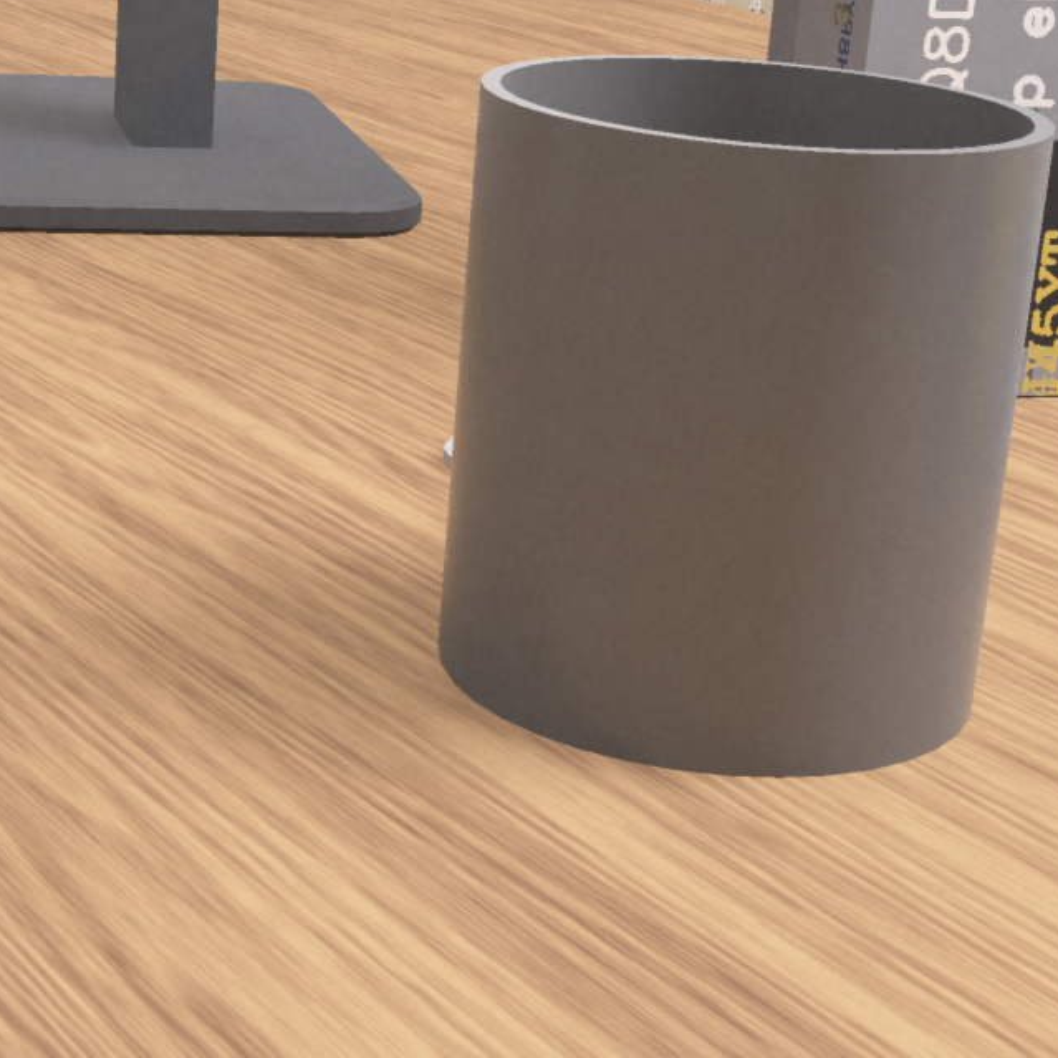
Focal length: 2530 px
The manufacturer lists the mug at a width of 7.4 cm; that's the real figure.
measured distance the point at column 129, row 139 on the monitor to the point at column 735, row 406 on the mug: 39.9 cm
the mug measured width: 7.4 cm
